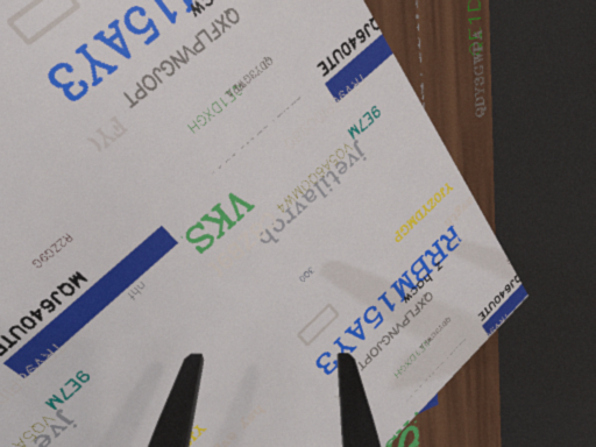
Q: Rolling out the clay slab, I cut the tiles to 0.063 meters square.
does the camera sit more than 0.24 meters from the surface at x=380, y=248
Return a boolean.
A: false
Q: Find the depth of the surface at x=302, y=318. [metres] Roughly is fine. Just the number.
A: 0.19
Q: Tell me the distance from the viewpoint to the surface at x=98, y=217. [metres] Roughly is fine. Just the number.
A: 0.16
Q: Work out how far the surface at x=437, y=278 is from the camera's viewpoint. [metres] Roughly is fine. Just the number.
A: 0.22
